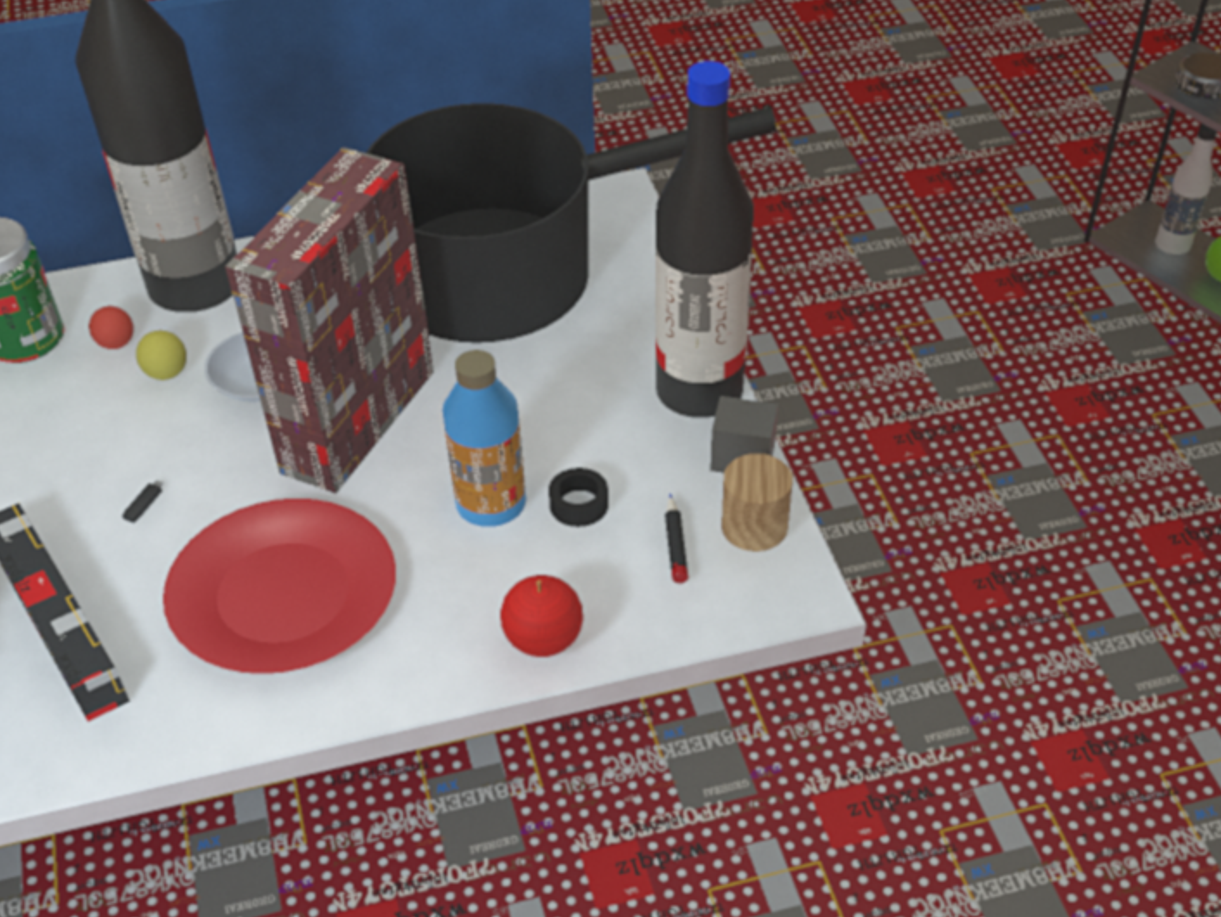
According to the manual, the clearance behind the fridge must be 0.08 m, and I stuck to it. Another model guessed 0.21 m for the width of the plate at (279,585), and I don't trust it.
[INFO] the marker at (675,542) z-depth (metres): 1.23
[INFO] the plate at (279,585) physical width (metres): 0.17
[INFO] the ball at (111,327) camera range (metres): 1.37
